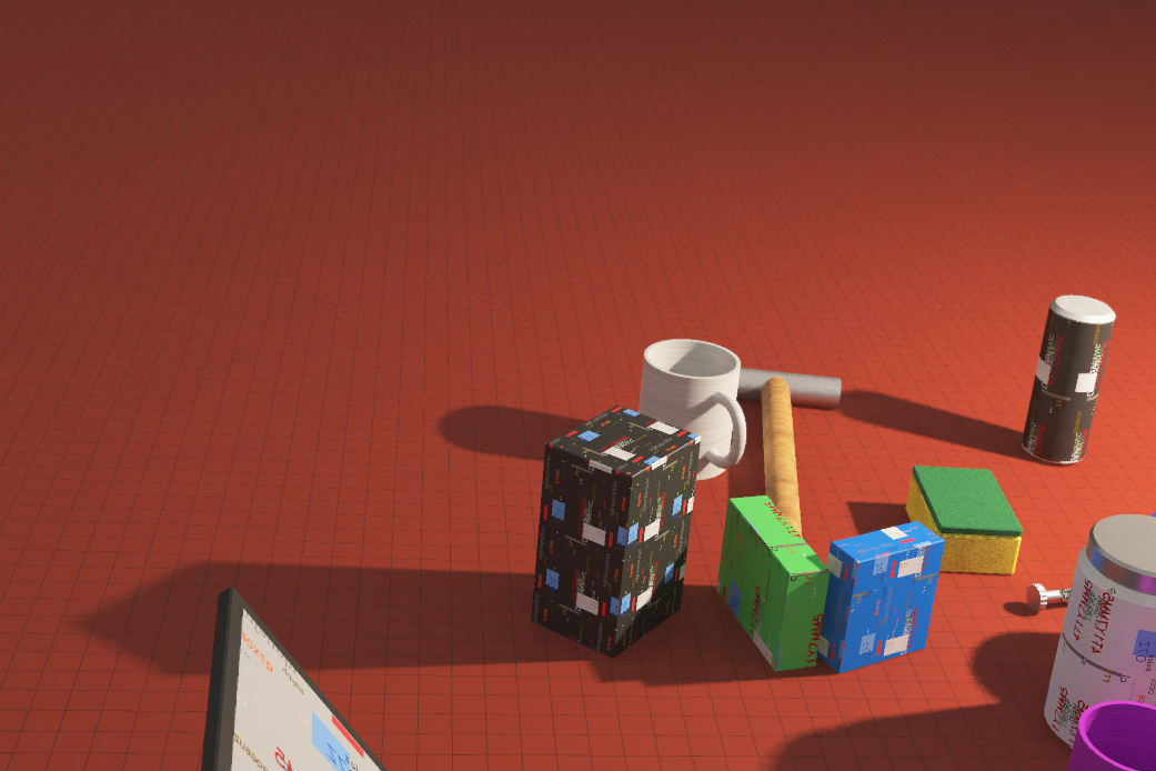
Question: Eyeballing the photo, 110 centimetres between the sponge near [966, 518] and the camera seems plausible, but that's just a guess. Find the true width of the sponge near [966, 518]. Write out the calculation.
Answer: Depth ≈ 126.4 cm
Edges: (910, 517), (1019, 523)
Size in pixels = √((1019 - 910)² + (523 - 517)²) = 109 px
Focal length ≈ 1730 px
True size = depth × size in pixels / focal length = 126.4 × 109 / 1730 = 8.0 cm
